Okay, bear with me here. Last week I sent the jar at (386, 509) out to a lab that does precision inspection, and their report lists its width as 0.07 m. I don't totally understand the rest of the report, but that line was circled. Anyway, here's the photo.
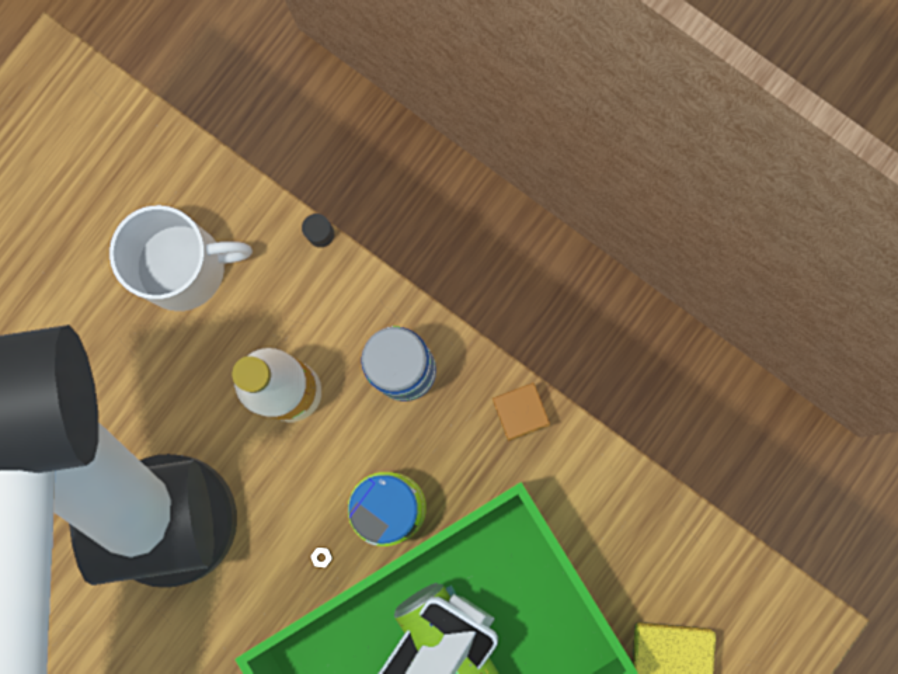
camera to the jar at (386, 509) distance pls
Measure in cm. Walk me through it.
True span ≈ 7.0 cm (your figure)
Edges: (348, 509), (425, 509)
Span in pixels = 425 − 348 = 77 px
Focal length ≈ 1520 px
Distance from the camera = focal length × true span / span in pixels = 1520 × 7.0 / 77 = 138.2 cm
